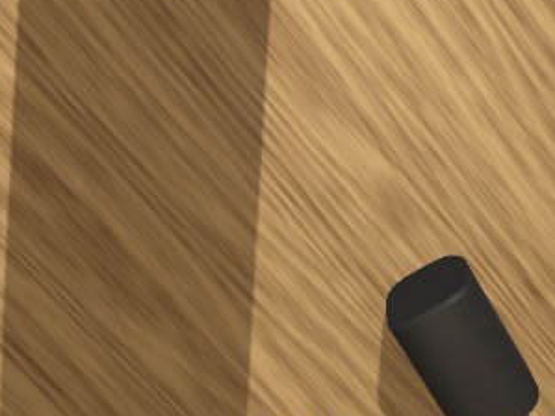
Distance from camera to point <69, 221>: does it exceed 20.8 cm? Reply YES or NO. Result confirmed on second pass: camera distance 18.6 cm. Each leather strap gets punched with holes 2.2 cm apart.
NO
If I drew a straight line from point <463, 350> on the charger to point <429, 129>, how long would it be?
Straight line: 5.9 cm.
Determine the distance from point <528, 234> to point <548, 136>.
Straight line: 2.8 cm.
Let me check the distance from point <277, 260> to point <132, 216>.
4.3 cm
